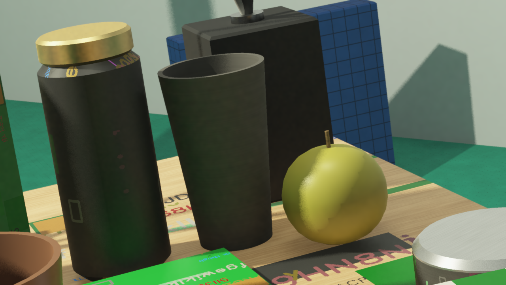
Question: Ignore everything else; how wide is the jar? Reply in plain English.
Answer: roughly 6 cm

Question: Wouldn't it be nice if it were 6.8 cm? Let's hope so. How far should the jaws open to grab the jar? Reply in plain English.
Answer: Approximately 6 cm.

